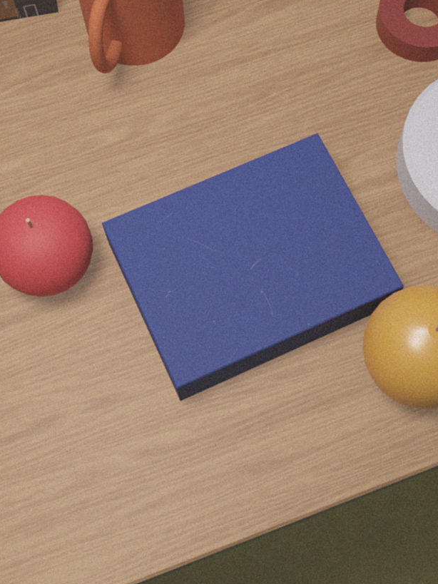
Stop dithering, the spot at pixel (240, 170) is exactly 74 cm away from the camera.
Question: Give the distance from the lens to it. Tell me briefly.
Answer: You said it's 74 cm.

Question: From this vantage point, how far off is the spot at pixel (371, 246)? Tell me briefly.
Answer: It's 71.4 cm away.

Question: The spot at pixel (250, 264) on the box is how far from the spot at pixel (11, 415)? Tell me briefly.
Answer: It comes to 22.7 cm.

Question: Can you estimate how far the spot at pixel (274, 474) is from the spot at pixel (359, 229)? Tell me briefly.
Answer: 20.7 cm

